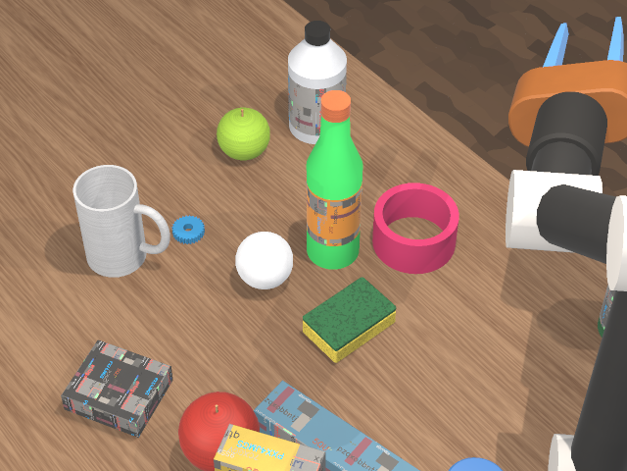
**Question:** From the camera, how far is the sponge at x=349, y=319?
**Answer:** 1.38 meters

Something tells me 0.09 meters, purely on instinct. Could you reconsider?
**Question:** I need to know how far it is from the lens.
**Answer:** 1.38 meters

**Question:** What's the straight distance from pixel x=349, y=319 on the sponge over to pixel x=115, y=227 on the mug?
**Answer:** 0.27 meters

